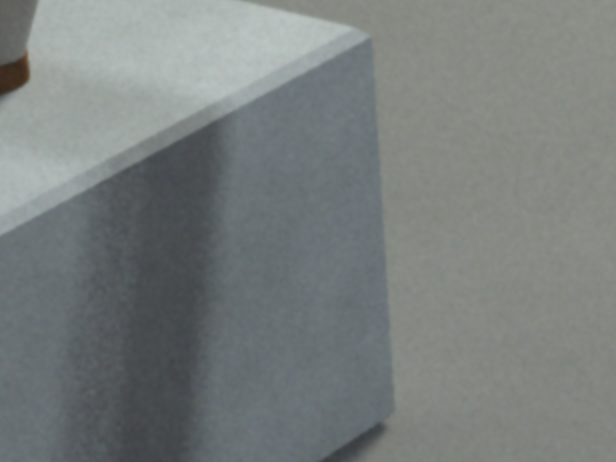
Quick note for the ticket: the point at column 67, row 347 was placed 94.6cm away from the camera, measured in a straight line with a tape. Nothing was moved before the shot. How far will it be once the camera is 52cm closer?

42.6cm

